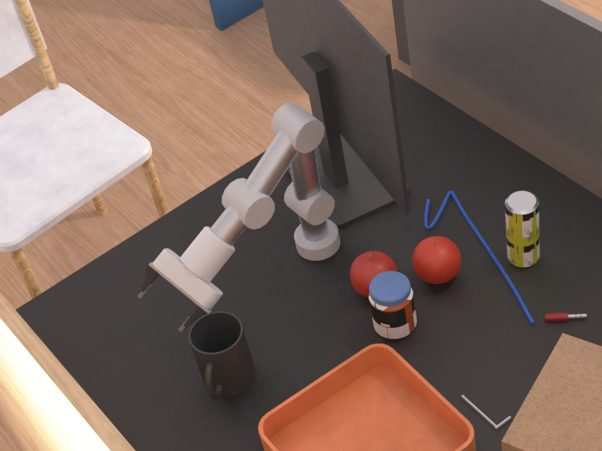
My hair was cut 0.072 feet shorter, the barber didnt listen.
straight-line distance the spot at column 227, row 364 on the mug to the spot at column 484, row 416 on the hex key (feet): 1.3
